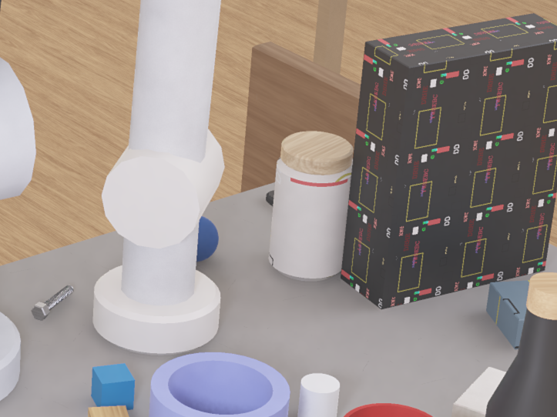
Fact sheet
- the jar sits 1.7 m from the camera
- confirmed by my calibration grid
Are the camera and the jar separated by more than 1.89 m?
no
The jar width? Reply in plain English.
0.06 m wide.
